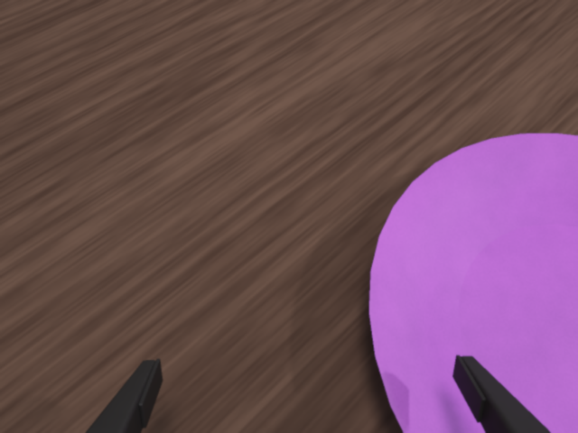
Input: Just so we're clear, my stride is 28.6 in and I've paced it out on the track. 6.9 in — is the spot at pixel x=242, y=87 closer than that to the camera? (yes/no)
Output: No.
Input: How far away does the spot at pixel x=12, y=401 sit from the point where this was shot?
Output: About 6.9 in.
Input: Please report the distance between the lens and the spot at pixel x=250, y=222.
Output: About 8.7 in.
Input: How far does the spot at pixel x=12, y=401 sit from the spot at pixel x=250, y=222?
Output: About 5 in.
